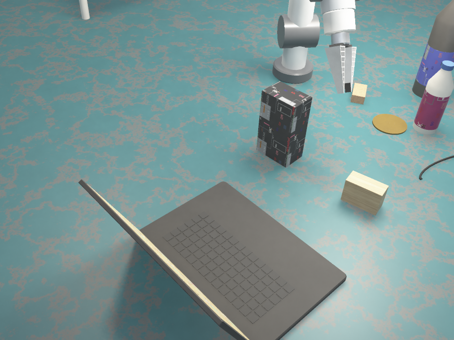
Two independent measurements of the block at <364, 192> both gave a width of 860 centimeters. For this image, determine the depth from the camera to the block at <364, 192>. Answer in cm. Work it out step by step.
860 centimeters can't be right, so I'll go by the picture.
Physical size ≈ 8.9 cm
Opposite edges: (344, 184), (383, 201)
Apparent size = √((383 - 344)² + (201 - 184)²) = 43 px
Focal length ≈ 480 px
Depth = focal length · physical size / apparent size = 480 · 8.9 / 43 = 99.3 cm
